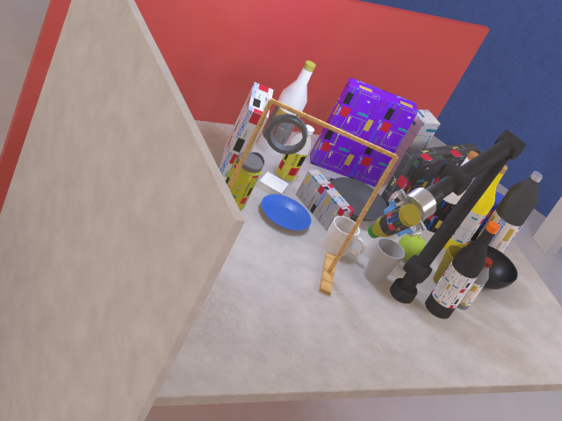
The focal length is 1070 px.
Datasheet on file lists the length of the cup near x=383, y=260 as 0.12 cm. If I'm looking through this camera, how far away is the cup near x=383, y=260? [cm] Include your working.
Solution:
0.12 cm can't be right, so I'll go by the picture.
True span ≈ 12.4 cm
Opposite edges: (366, 278), (396, 242)
Span in pixels = √((396 − 366)² + (278 − 242)²) = 47 px
Distance from the camera = focal length × true span / span in pixels = 1070 × 12.4 / 47 = 282.3 cm
